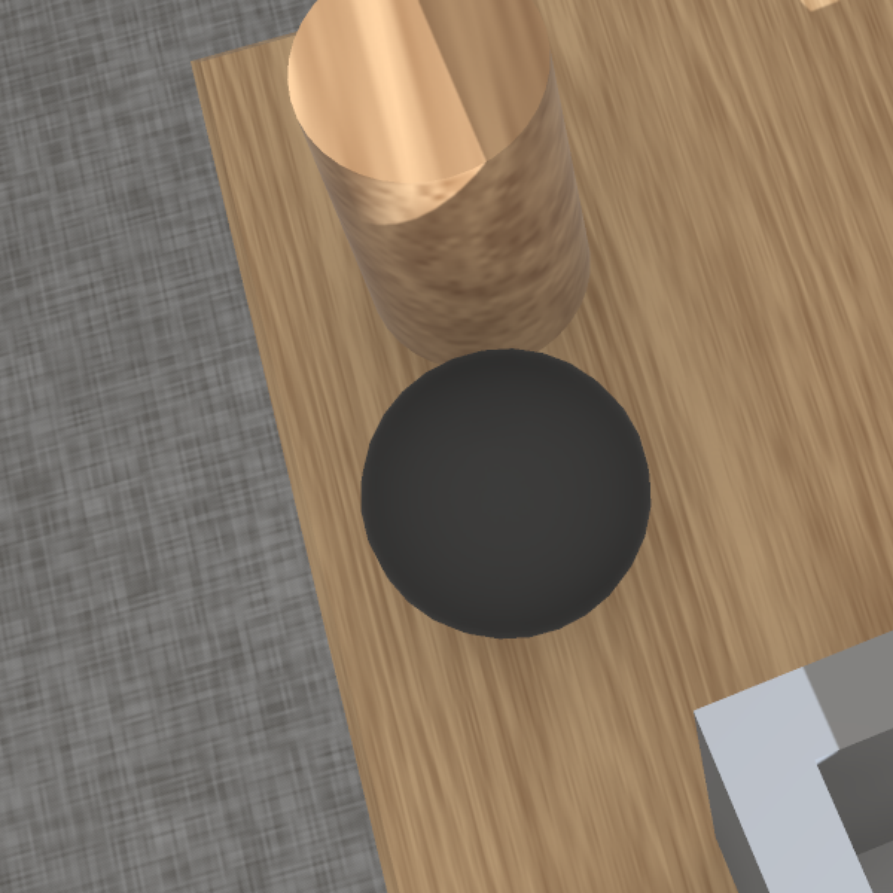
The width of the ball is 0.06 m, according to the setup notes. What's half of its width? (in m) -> 0.03 m
